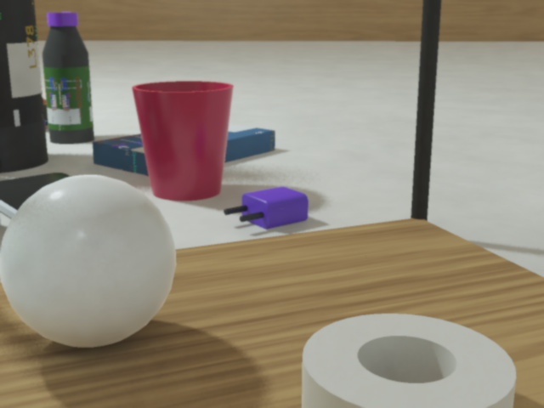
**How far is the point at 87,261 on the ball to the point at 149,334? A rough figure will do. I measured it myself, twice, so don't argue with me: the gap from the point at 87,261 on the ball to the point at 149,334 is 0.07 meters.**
0.07 meters.

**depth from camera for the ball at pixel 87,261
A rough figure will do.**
0.3 meters.

